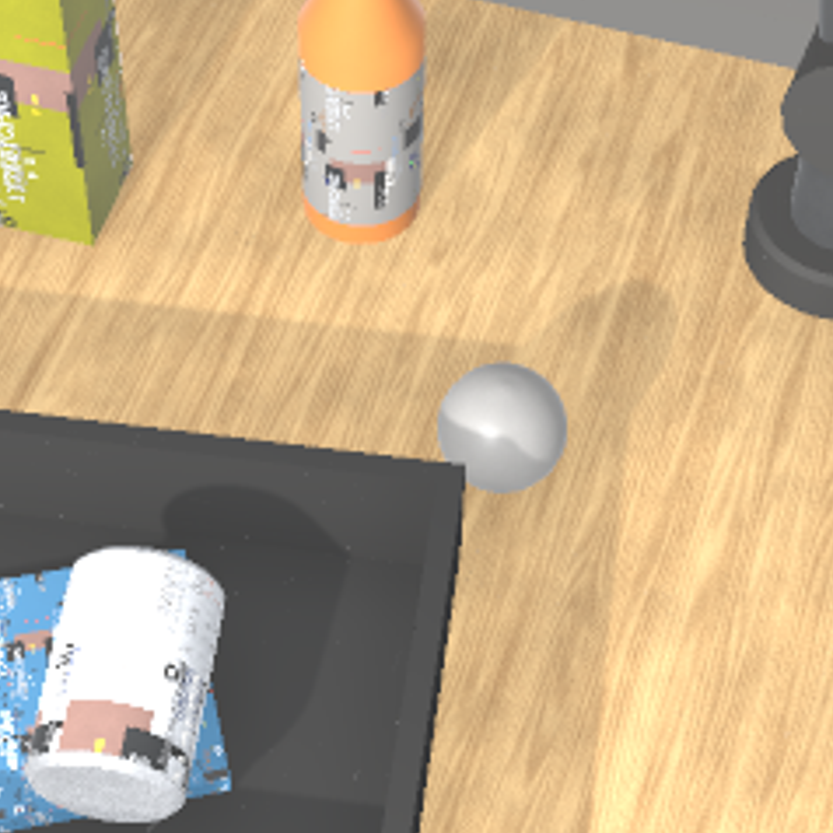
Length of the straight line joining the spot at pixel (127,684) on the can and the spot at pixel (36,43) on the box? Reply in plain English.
Somewhere around 13.9 in.
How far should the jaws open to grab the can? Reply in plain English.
2.8 in wide.
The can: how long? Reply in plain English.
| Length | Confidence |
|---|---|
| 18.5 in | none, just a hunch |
Roughly 4.9 in.
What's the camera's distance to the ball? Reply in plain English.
45 in or so.
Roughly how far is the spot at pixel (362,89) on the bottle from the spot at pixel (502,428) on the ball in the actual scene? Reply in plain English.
Straight line: 7.8 in.
